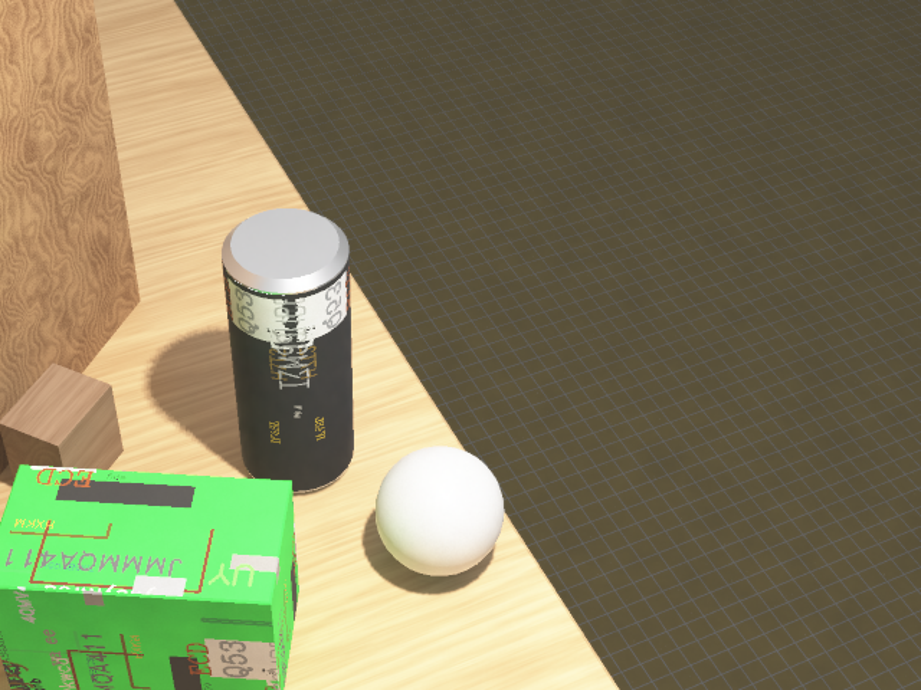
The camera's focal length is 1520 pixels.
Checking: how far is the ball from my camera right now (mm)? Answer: In camera coordinates, the ball has a depth of 638 millimetres.
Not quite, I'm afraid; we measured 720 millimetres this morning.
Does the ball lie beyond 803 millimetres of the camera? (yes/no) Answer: no
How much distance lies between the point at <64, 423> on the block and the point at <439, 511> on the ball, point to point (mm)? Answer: The vector from the point at <64, 423> on the block to the point at <439, 511> on the ball has a length of 196 millimetres.
